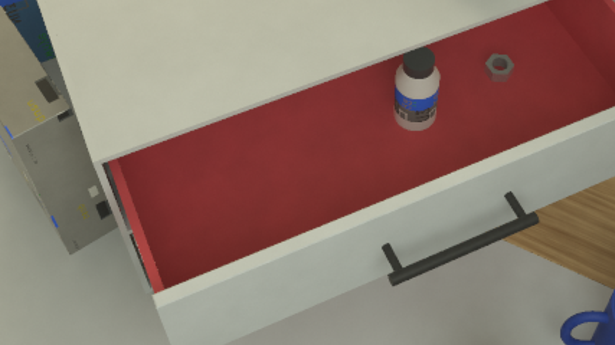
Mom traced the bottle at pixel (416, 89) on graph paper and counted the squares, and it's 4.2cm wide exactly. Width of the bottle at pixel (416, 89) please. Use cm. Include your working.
True size = 4.2 cm (from the question)
No estimate is needed, so the answer is 4.2 cm.
